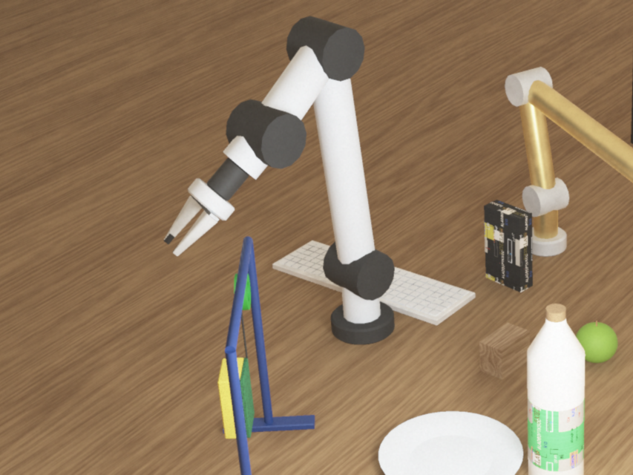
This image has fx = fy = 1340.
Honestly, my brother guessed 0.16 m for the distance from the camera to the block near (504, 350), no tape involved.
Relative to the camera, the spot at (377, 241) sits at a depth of 2.95 m.
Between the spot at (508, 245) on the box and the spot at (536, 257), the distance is 0.17 m.
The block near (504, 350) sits 2.41 m from the camera.
